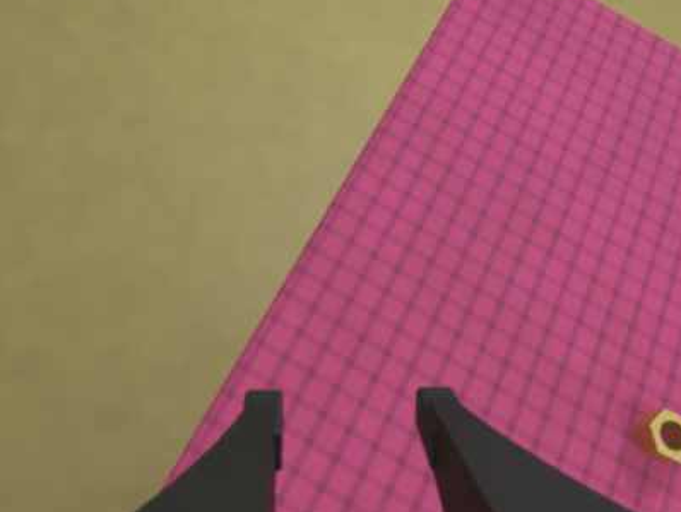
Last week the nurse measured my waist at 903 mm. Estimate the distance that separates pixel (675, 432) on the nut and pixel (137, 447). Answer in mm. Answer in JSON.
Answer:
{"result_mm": 965}
